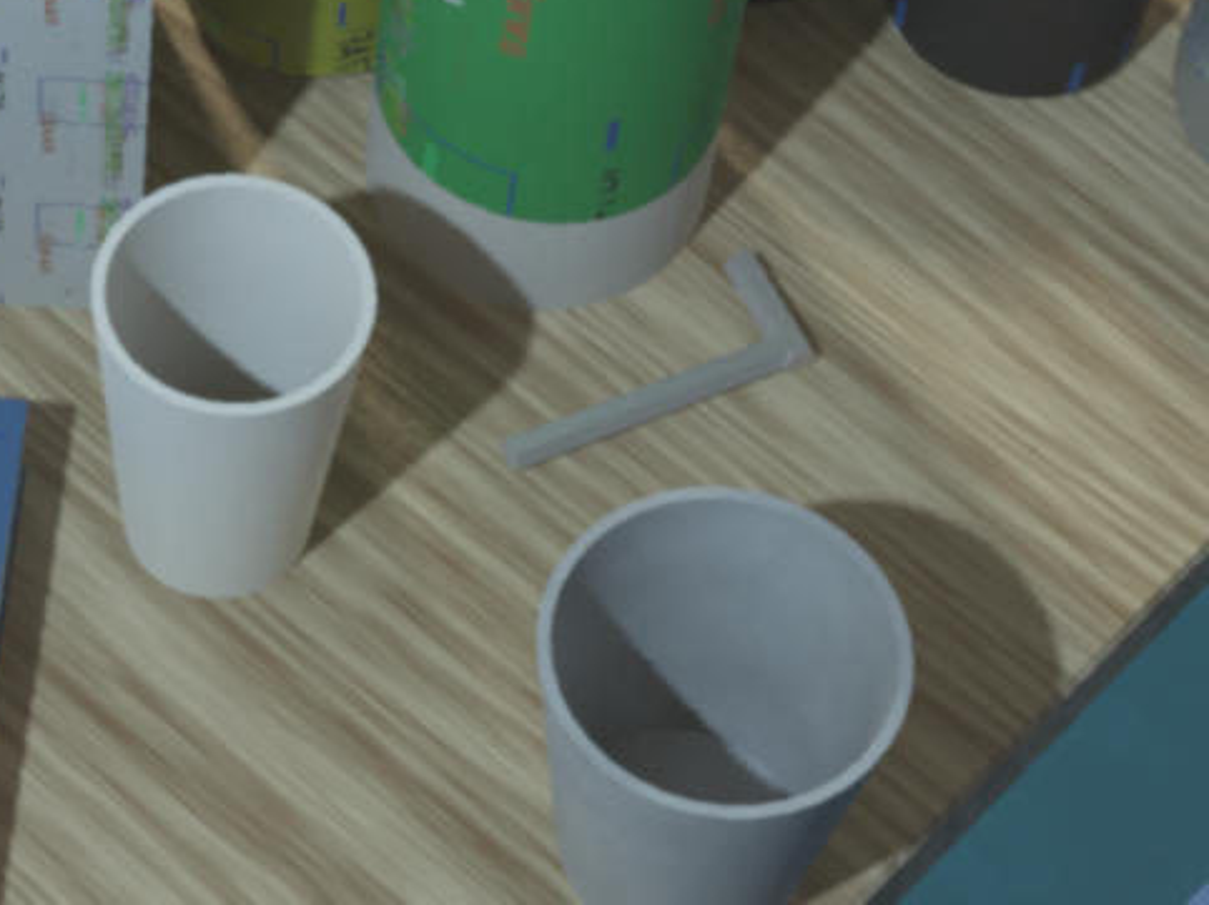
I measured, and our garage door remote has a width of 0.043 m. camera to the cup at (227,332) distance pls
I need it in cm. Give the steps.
True span ~ 6.1 cm
Endpoints: (98, 346), (343, 421)
Apparent span = sqrt((343 - 98)**2 + (421 - 346)**2) = 256 px
Focal length ~ 5520 px
Depth = focal length * true span / apparent span = 5520 * 6.1 / 256 = 131.5 cm
